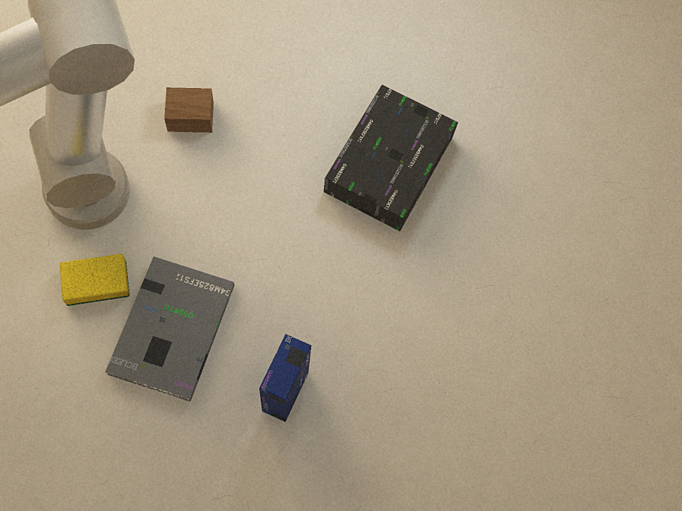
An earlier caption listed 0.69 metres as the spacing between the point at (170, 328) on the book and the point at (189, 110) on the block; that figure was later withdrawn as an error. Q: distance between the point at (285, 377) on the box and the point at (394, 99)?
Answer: 0.57 metres
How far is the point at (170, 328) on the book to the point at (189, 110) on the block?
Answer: 0.39 metres
